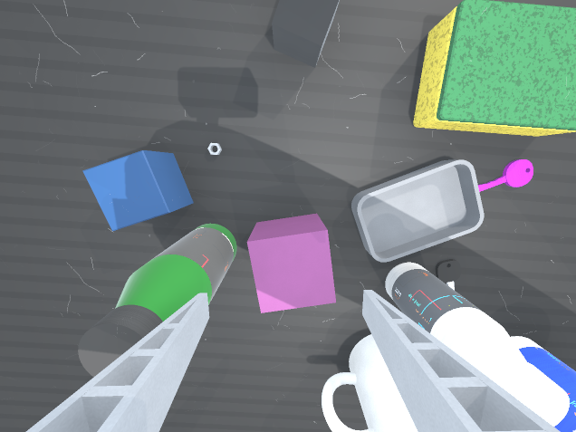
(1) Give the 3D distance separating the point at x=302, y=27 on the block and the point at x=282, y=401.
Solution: 35.2 centimetres
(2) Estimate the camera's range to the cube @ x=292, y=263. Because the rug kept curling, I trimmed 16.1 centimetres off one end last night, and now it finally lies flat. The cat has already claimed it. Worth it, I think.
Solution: 16.8 centimetres
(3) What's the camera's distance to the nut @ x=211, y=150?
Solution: 20.2 centimetres
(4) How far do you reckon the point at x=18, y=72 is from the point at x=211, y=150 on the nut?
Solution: 16.6 centimetres
